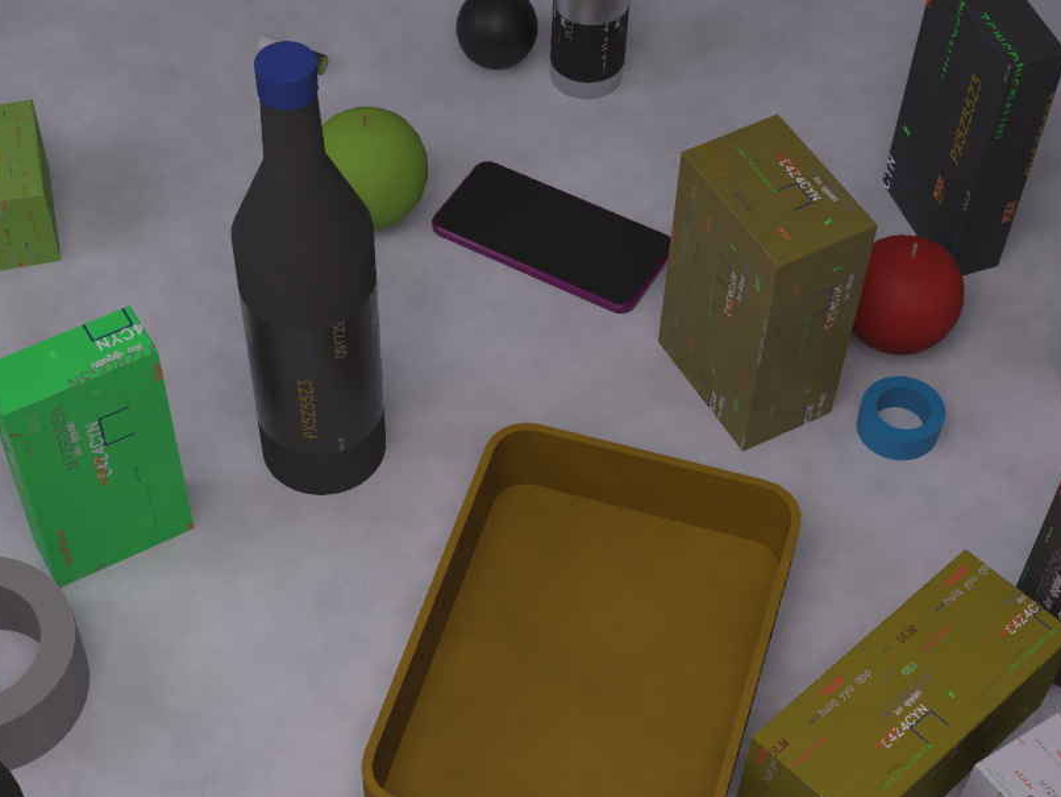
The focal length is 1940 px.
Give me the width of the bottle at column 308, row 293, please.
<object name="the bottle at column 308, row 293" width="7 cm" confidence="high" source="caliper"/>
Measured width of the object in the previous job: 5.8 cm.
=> 7 cm
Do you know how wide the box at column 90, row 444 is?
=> 9 cm
